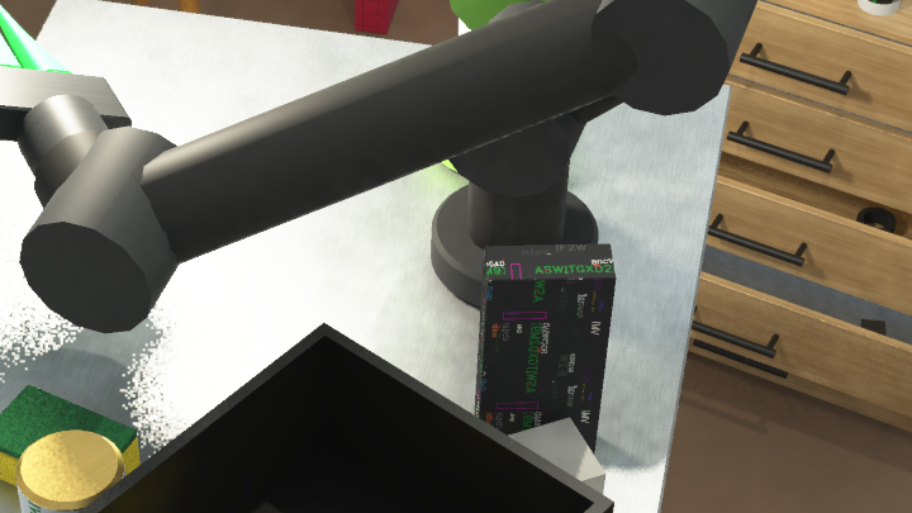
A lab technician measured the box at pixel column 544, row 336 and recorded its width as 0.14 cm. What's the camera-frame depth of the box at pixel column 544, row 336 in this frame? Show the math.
0.14 cm can't be right, so I'll go by the picture.
Physical span ≈ 9.1 cm
Edge pixels: (479, 340), (607, 348)
Apparent span = √((607 - 479)² + (348 - 340)²) = 128 px
Focal length ≈ 2170 px
Depth = focal length × physical span / apparent span = 2170 × 9.1 / 128 = 154.3 cm
